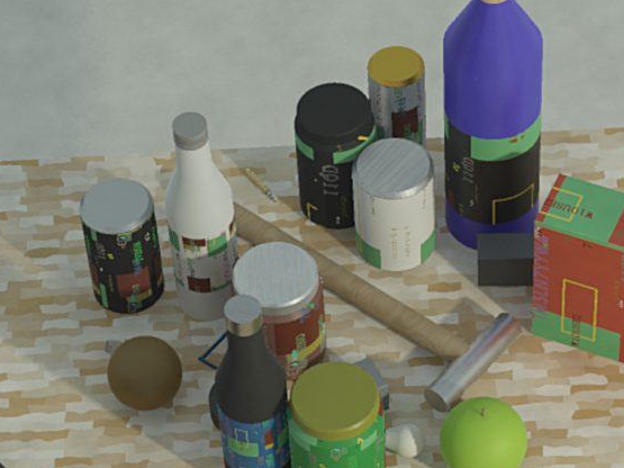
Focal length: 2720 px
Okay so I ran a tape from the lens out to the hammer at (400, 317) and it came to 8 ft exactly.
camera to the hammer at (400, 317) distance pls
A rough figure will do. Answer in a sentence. It's 8 ft away.
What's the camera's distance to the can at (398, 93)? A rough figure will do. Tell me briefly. Depth: 8 ft.
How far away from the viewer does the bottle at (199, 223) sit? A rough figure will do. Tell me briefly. 8 ft.
